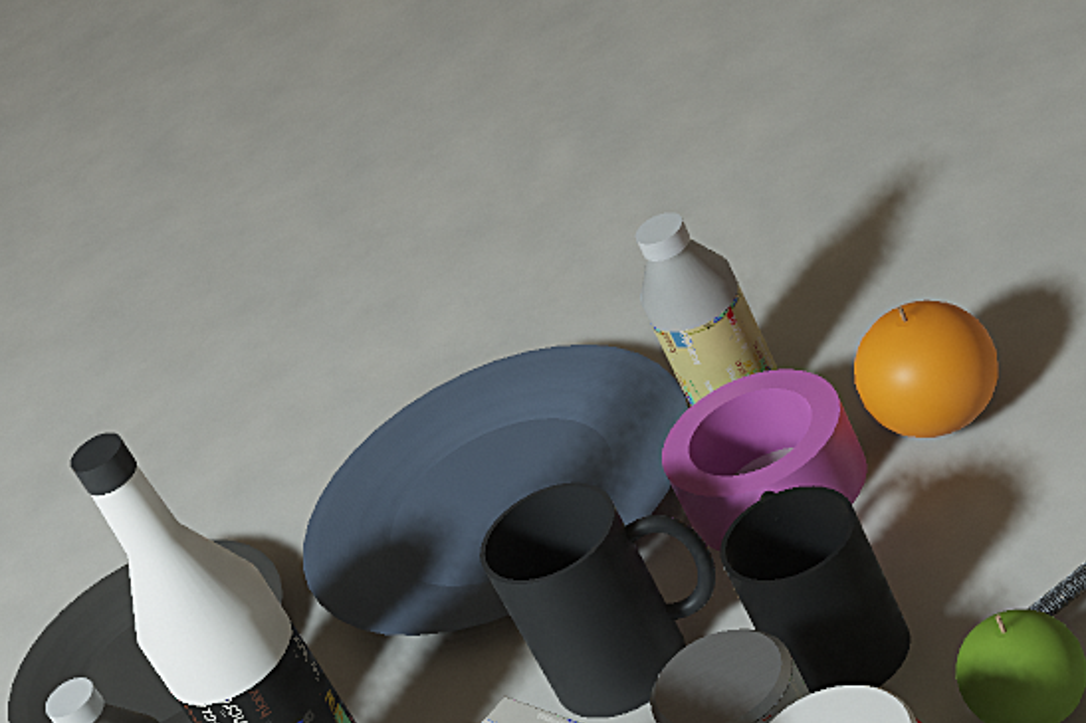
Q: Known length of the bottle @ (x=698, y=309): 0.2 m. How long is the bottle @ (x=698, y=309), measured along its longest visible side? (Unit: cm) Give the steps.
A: Actual size = 20.0 cm, as given
There's nothing to calculate: the length is 20.0 cm.
